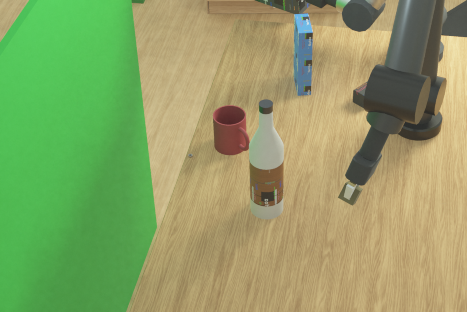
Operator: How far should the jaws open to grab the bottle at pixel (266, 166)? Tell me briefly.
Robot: Something like 0.07 m.
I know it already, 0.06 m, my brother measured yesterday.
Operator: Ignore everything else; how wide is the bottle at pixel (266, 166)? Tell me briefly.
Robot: 0.06 m
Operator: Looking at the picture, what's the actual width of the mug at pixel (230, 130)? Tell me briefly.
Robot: 0.07 m wide.
